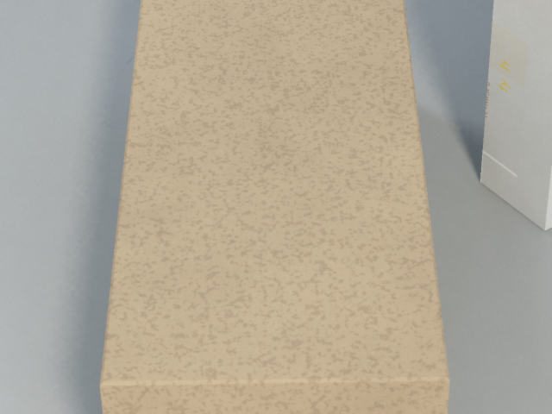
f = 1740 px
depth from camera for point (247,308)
49.6cm, roughly.

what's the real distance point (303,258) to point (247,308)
Around 2.7cm.

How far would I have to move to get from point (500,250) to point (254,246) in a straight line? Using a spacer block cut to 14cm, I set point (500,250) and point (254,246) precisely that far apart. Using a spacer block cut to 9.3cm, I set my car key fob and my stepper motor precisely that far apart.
Based on your figure, 14cm.

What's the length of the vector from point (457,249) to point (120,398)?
19.4cm

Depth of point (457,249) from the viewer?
That's 66.7cm.

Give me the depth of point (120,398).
It's 51.7cm away.

